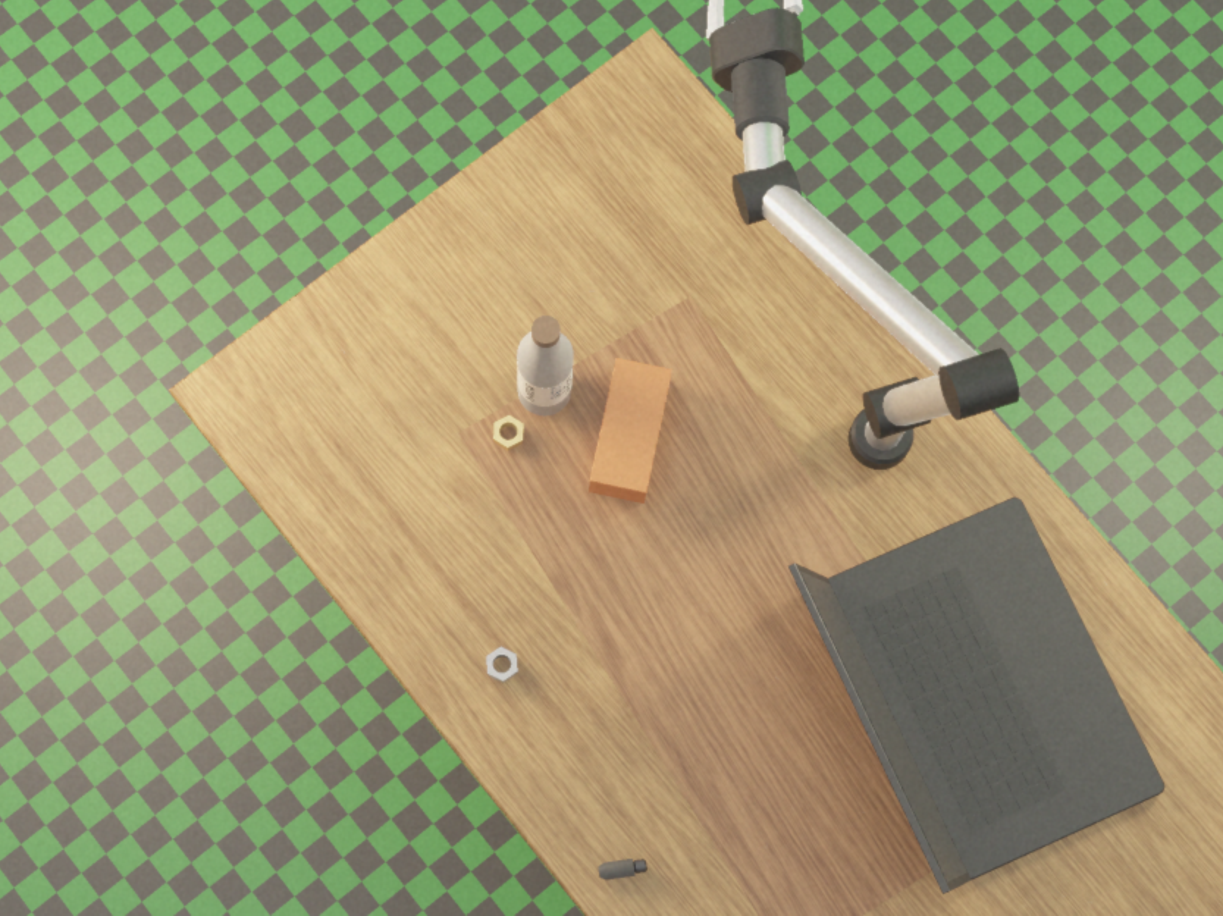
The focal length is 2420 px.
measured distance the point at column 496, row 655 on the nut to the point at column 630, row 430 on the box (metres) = 0.28
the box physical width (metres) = 0.06
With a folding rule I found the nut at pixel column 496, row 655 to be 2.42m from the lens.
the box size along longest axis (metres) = 0.14
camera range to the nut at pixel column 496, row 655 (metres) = 2.42
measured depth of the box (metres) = 2.45
